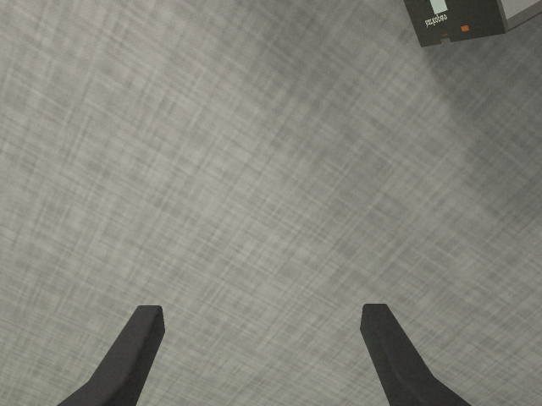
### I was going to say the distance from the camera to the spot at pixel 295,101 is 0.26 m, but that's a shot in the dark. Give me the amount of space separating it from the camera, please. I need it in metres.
roughly 0.187 meters

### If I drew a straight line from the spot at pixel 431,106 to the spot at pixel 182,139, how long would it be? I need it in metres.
roughly 0.148 meters

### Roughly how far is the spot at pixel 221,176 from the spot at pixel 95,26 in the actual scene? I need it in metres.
roughly 0.106 meters

